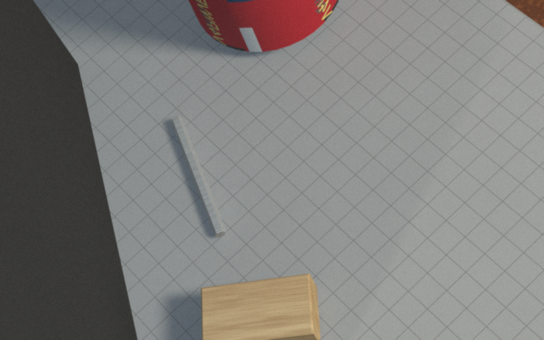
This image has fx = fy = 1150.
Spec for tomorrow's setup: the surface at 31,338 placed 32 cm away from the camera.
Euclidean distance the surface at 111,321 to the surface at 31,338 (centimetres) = 9.7
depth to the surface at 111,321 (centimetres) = 43.5
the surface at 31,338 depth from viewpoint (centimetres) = 33.8
